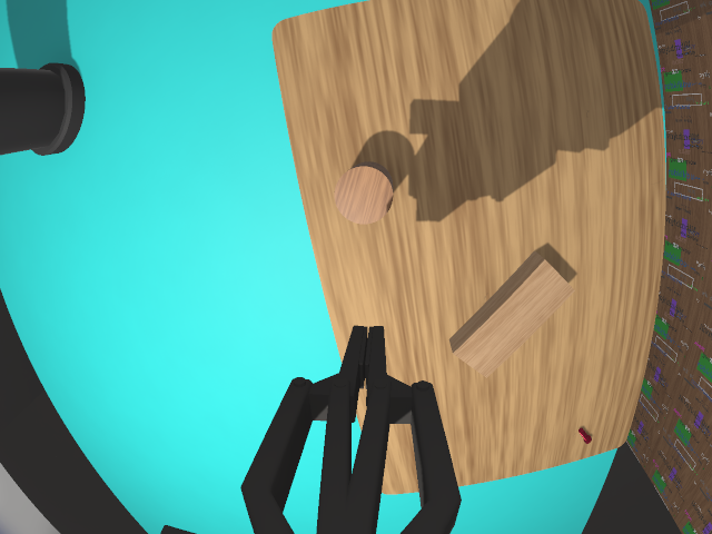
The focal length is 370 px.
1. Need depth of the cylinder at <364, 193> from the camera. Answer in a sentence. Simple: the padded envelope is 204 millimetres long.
The range from the camera to the cylinder at <364, 193> is 216 millimetres.
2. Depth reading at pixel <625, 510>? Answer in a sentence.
The range from the camera to pixel <625, 510> is 1556 millimetres.
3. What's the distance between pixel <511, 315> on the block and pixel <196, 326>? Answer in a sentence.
In the real scene, pixel <511, 315> on the block and pixel <196, 326> are separated by 273 millimetres, point to point.
